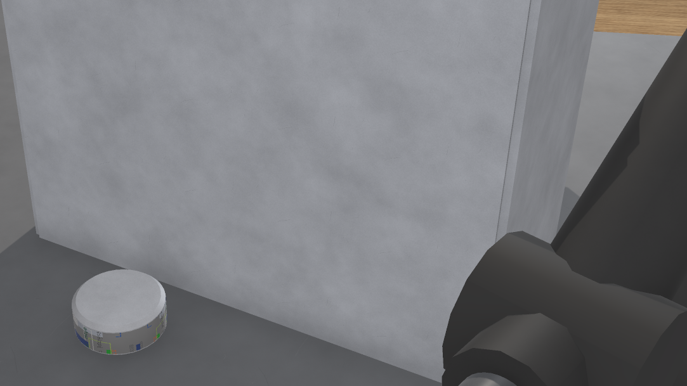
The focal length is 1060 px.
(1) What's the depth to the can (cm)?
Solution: 94.7 cm
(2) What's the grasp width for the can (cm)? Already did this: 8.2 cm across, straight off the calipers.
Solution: 8.2 cm
